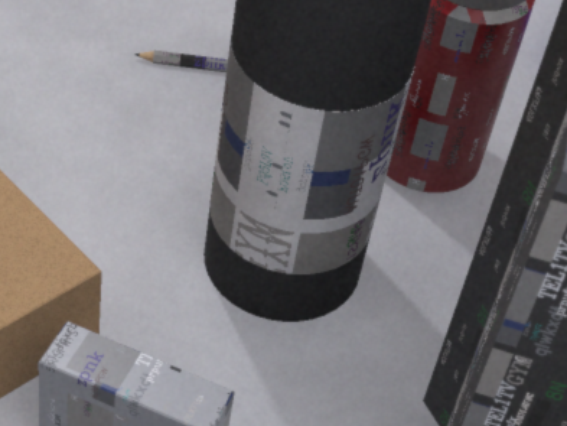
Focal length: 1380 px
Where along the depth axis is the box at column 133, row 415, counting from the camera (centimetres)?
~61.8 cm.
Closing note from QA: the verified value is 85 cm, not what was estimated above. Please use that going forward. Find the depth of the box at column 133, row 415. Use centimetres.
85 cm.
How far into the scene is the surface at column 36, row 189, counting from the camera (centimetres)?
~107.2 cm.
